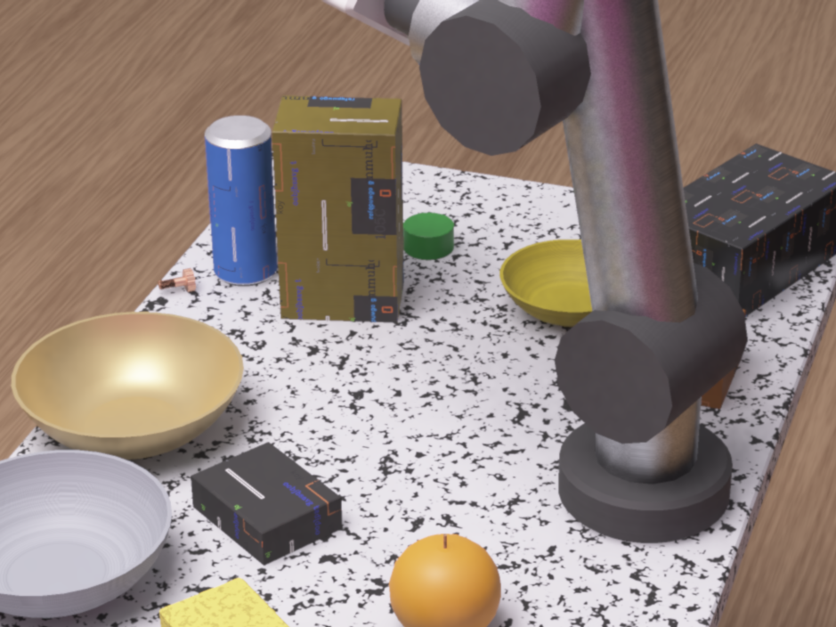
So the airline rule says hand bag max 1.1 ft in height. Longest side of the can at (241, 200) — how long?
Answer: 0.5 ft
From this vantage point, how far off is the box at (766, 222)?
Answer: 5.9 ft
